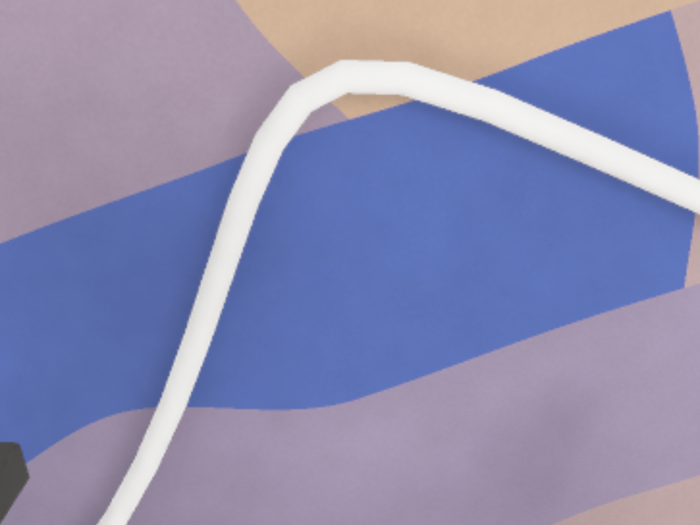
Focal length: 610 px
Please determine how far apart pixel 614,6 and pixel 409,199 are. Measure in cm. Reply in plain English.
Approximately 4.7cm.
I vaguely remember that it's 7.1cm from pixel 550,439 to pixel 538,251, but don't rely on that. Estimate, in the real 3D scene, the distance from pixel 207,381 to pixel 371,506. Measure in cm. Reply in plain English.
I'd say 5cm.
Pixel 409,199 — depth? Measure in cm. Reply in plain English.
The camera is 11.3cm from pixel 409,199.
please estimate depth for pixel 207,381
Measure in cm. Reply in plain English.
Around 13.2cm.
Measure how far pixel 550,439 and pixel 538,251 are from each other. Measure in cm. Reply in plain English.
Roughly 4.6cm in a straight line.
